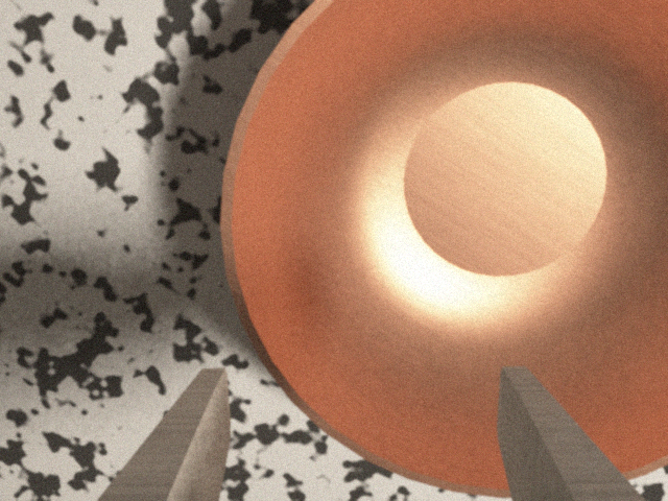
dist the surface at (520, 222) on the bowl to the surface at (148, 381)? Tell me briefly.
Just about 14.7 cm.
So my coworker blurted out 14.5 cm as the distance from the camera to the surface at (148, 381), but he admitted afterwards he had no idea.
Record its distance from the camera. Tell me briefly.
Somewhere near 29.3 cm.
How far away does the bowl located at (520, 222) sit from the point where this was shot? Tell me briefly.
It's roughly 25.6 cm from the lens.
